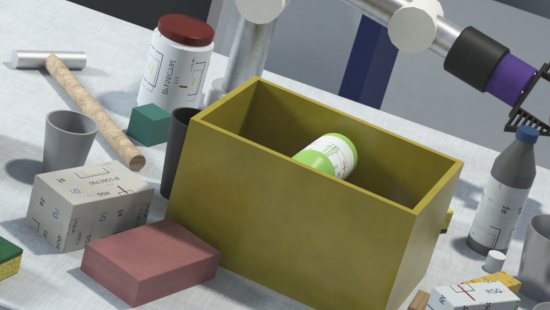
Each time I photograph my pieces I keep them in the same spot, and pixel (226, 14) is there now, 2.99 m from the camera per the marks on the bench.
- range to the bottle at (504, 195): 1.7 m
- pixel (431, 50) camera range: 1.83 m
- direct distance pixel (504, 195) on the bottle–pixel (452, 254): 0.09 m
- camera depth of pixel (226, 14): 2.99 m
